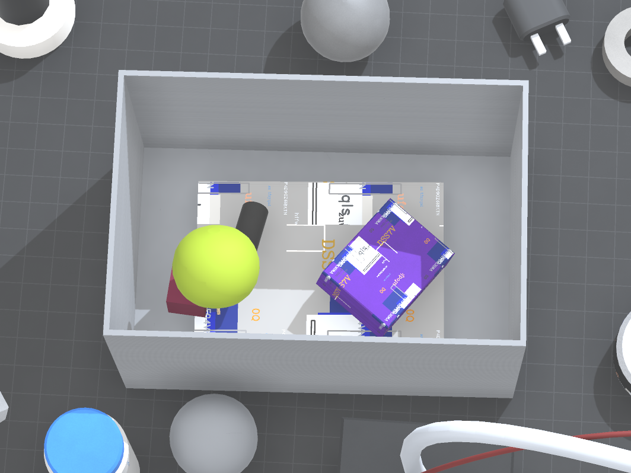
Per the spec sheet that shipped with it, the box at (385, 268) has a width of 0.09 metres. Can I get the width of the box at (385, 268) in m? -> 0.09 metres
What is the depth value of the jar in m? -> About 1.8 metres
